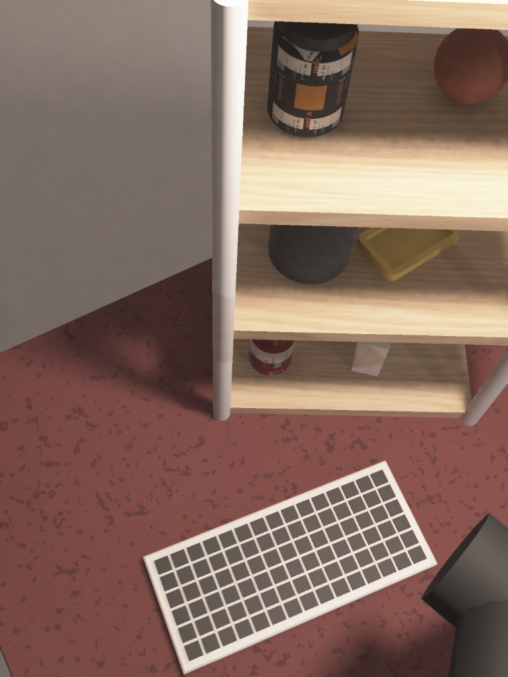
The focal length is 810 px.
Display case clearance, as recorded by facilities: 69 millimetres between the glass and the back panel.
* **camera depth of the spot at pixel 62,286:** 1904 millimetres
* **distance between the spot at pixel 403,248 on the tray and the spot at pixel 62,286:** 1219 millimetres
